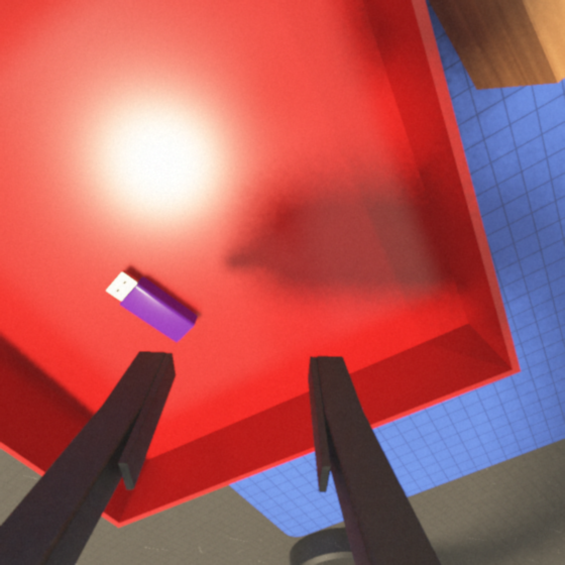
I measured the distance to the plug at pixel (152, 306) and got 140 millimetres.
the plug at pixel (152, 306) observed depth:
140 millimetres
